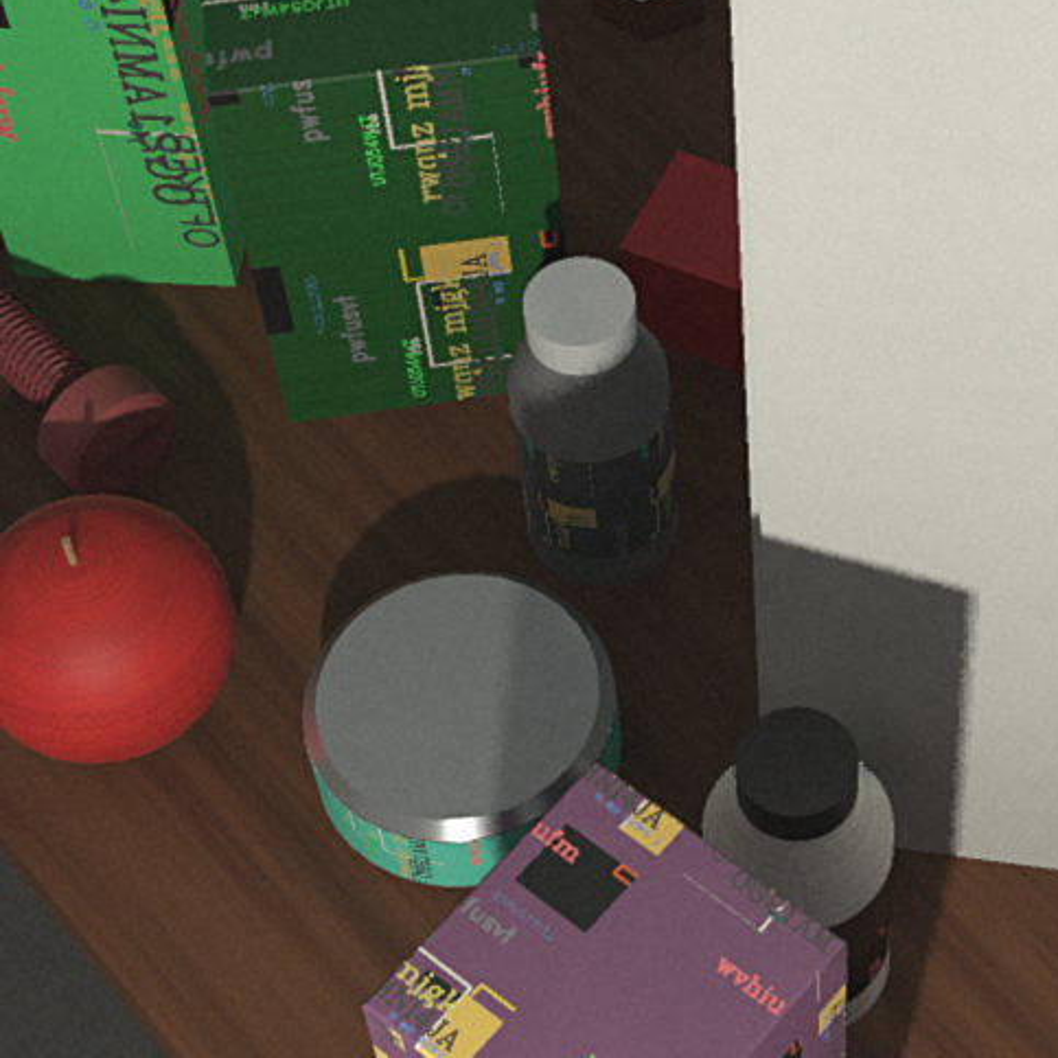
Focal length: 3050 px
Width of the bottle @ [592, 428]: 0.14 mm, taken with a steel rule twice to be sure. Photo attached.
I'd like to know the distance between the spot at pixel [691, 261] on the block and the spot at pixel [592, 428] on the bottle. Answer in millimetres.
96 mm

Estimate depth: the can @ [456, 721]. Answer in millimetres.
823 mm

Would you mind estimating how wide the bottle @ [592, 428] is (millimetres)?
Roughly 43 mm. The 0.14 mm figure must have the wrong number or unit.

